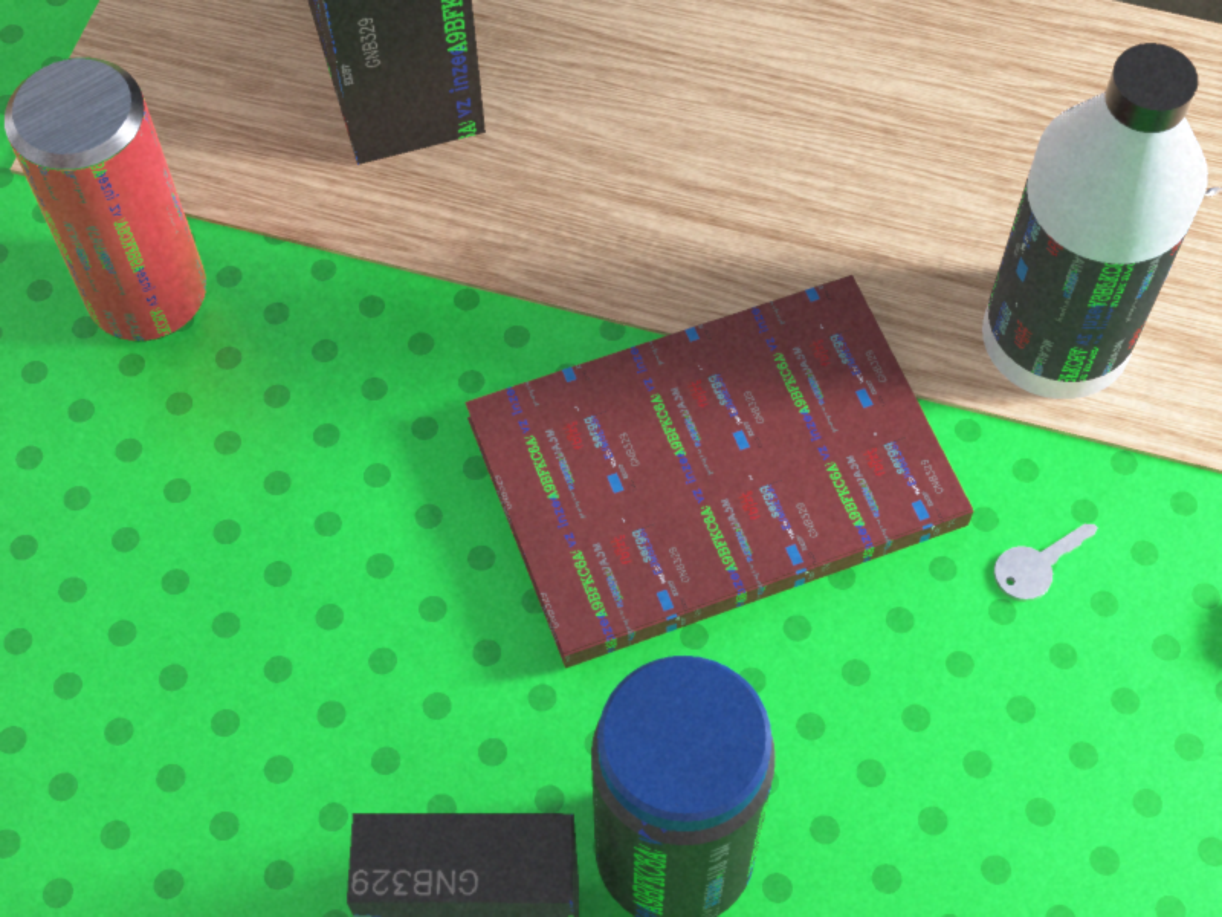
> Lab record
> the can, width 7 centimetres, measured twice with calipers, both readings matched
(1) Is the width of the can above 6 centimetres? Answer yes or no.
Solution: yes
